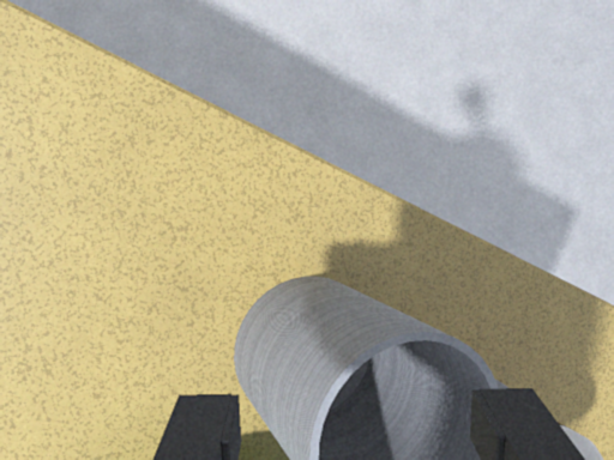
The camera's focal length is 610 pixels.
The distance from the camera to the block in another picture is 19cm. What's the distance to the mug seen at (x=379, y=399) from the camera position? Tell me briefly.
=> It's about 29.5cm away.
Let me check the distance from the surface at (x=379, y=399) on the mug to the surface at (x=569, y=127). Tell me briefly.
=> My estimate is 129.9cm.
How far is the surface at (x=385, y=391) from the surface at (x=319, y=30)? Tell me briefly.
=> My estimate is 100cm.
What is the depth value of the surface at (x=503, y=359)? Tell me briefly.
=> Depth: 35.2cm.
